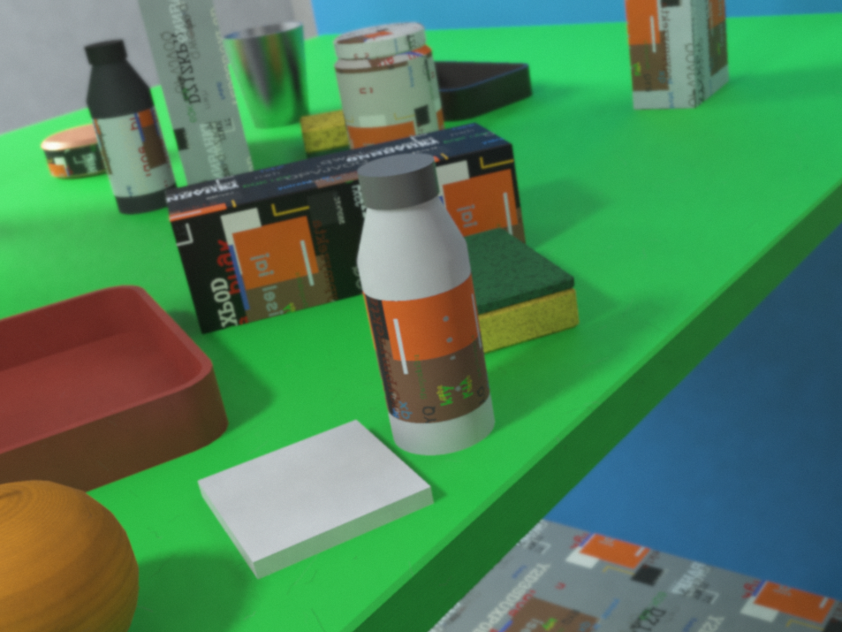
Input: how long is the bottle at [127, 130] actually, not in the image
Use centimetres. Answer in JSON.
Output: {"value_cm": 13.2}
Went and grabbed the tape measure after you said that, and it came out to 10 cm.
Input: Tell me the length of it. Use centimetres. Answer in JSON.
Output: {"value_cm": 10}
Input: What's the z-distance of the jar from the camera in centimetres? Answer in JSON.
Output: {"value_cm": 62.7}
